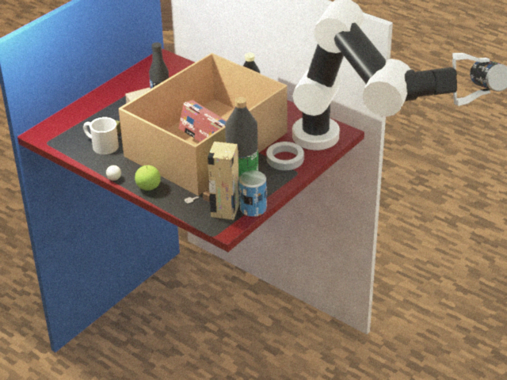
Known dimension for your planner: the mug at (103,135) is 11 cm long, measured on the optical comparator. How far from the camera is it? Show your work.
Actual size = 11.0 cm (your figure)
Opposite edges: (97, 119), (109, 153)
Size in the image = √((109 - 97)² + (153 - 119)²) = 36 px
Focal length ≈ 1060 px
Distance = focal length · actual size / size in the image = 1060 · 11.0 / 36 = 323.9 cm
